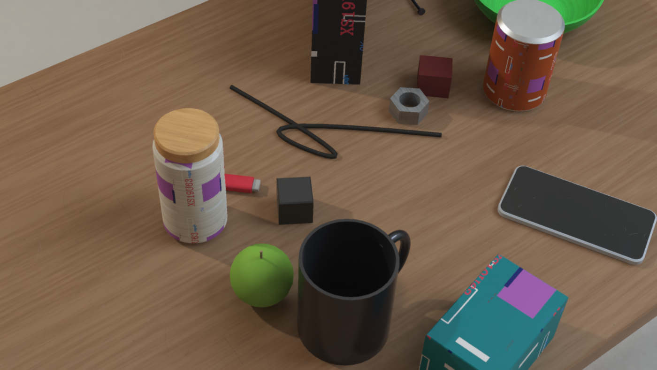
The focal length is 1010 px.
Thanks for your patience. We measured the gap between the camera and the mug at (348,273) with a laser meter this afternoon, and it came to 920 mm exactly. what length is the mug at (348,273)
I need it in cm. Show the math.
Depth = 92.0 cm, as given
Endpoints: (326, 362), (361, 220)
Apparent size = sqrt((361 - 326)^2 + (362 - 220)^2) = 146 px
Physical size = depth * apparent size / focal length = 92.0 * 146 / 1010 = 13.3 cm
